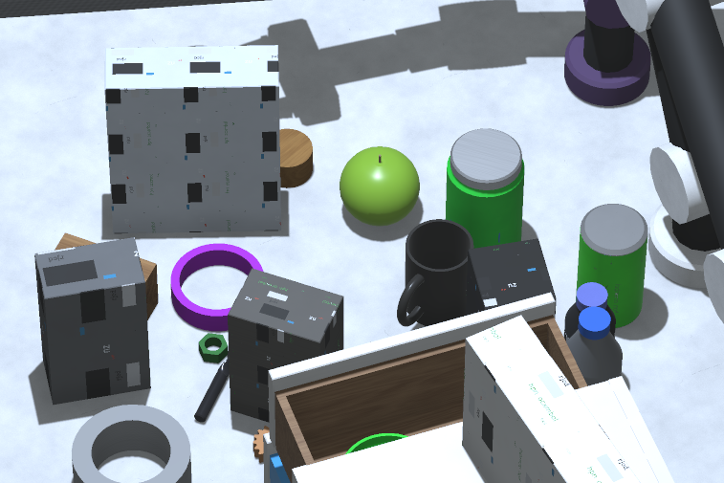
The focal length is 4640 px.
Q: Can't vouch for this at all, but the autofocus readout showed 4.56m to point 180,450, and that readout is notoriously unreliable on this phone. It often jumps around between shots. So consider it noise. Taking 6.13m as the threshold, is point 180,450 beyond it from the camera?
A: No.
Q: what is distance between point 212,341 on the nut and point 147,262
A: 0.1m.
